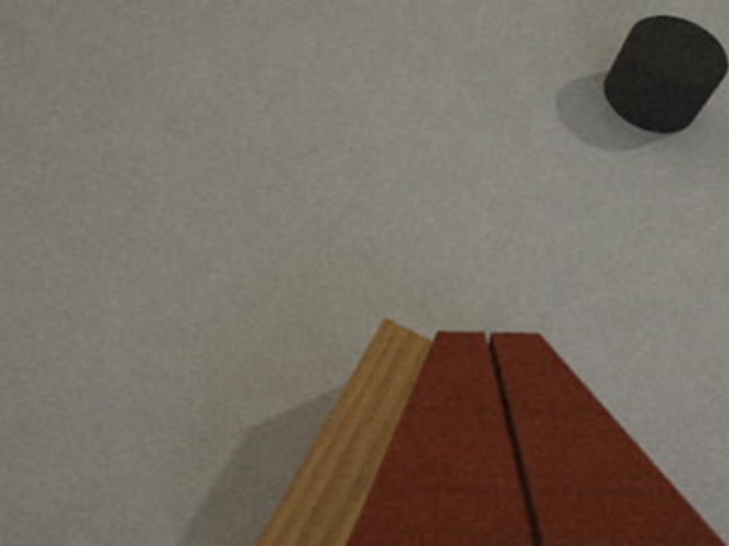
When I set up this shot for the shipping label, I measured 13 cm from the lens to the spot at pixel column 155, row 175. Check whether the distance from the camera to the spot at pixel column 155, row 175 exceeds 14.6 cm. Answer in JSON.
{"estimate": false}
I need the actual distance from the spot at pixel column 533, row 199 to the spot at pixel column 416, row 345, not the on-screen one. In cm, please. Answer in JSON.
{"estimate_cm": 5.5}
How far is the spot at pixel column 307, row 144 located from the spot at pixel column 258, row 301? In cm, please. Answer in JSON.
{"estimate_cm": 3.7}
